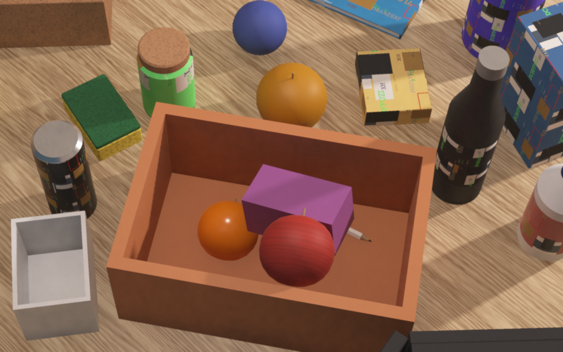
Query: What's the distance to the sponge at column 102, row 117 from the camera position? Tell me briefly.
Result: About 1243 mm from the camera.
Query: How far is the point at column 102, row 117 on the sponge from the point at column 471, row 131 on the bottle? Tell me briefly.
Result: approx 423 mm
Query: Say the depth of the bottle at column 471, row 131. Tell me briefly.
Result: Depth: 1111 mm.
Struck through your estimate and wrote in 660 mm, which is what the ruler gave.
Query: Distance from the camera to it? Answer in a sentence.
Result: The depth is 660 mm.
